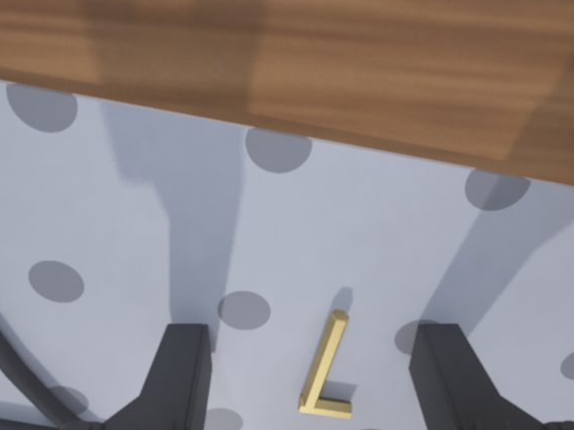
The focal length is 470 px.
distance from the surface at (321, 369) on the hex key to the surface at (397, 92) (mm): 74
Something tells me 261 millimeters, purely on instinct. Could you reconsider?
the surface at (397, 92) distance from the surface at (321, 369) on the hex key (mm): 74
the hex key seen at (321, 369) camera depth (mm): 125
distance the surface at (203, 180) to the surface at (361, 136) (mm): 34
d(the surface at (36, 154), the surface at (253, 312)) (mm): 62
